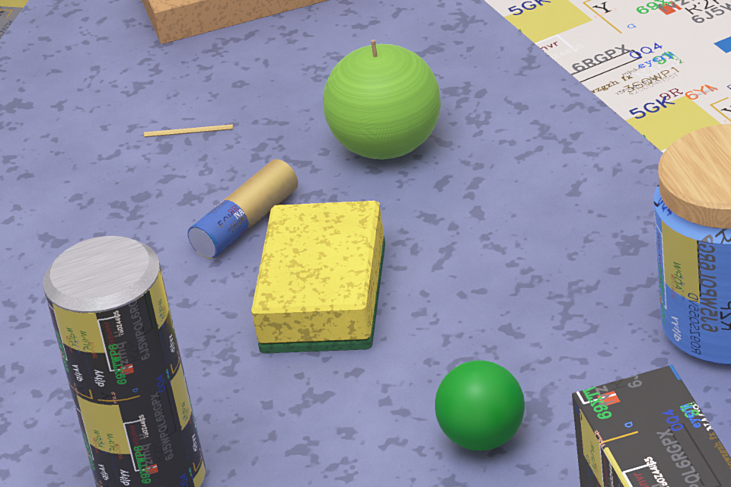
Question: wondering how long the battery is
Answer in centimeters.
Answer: 7.3 cm

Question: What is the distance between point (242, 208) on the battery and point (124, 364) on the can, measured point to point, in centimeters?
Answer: 23.3 cm

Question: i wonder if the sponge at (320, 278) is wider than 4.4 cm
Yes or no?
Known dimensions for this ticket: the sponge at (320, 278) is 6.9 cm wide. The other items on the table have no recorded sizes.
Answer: Yes

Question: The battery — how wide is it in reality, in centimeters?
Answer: 2.2 cm

